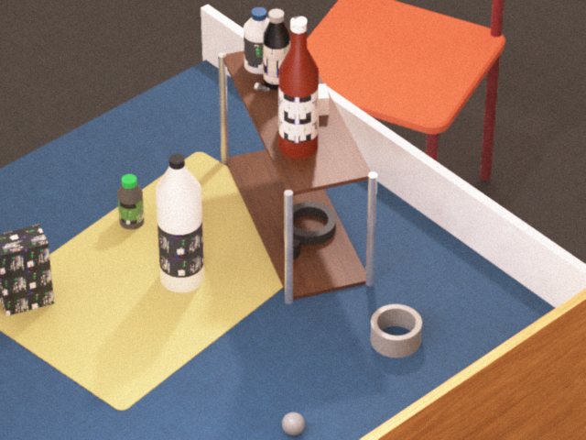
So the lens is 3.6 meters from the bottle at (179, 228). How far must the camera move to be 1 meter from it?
2.6 meters
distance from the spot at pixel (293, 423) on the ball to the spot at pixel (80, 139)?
about 0.82 meters
